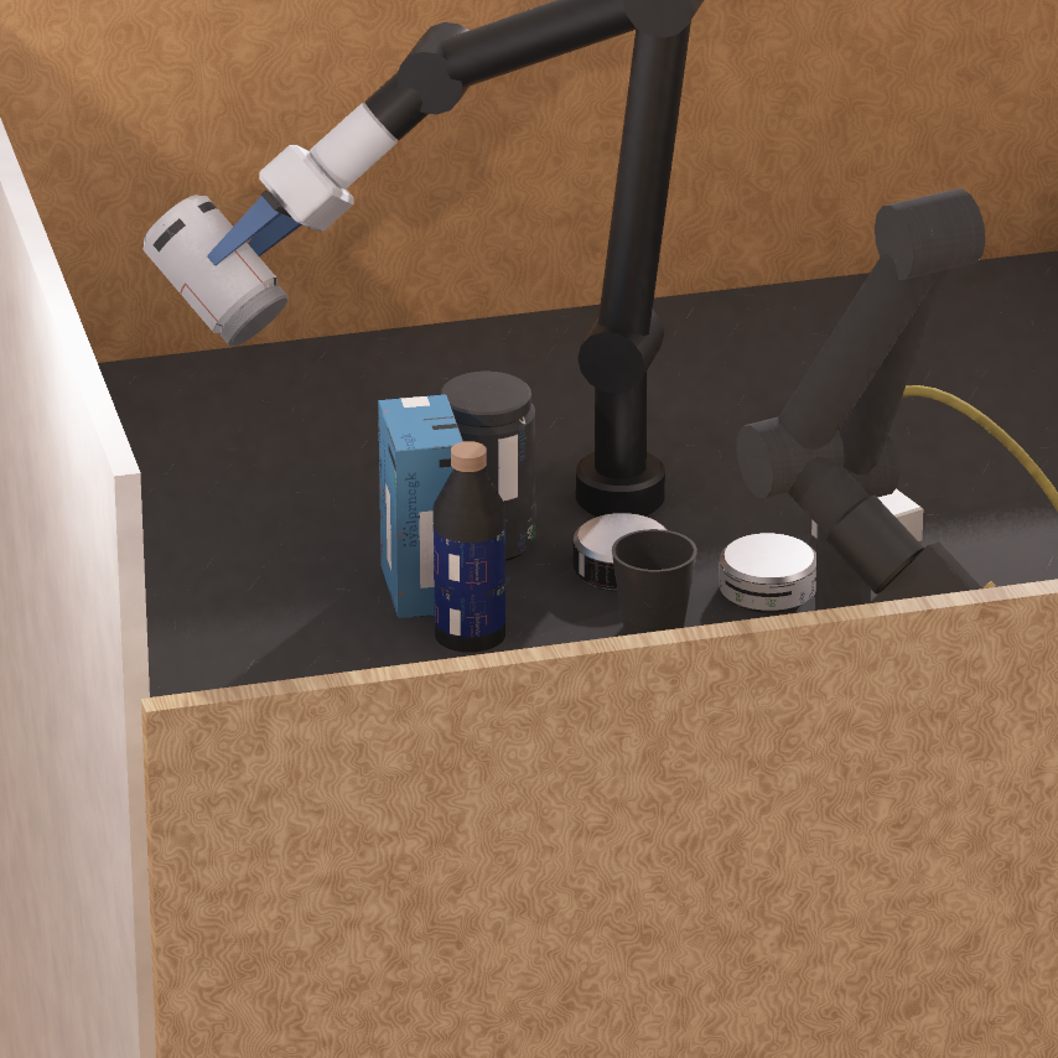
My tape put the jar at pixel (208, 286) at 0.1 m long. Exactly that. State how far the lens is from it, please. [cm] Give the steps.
Actual size ≈ 10.0 cm (given)
Edge pixels: (166, 212), (264, 327)
Apparent size = √((264 − 166)² + (327 − 212)²) = 151 px
Focal length ≈ 5640 px
Distance = focal length × actual size / apparent size = 5640 × 10.0 / 151 = 373.5 cm
